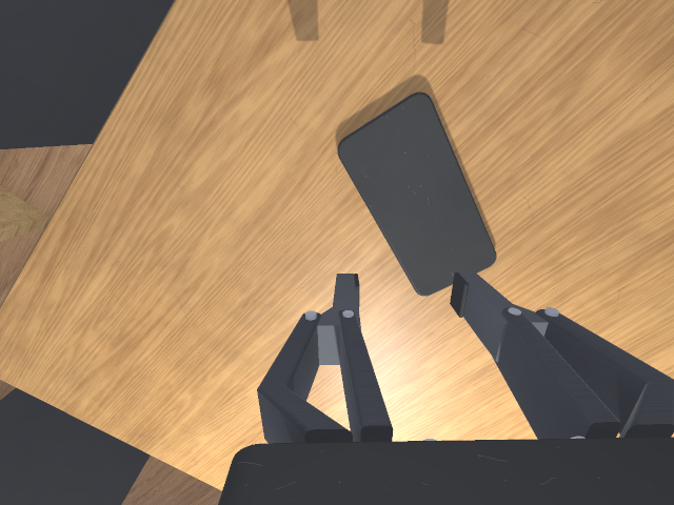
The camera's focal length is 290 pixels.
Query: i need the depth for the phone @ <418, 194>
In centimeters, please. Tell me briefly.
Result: Somewhere near 22 centimeters.
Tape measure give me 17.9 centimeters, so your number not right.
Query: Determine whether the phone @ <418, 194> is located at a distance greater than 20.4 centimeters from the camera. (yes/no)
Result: No
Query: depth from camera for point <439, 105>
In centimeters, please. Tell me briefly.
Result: The camera is 16.5 centimeters from point <439, 105>.
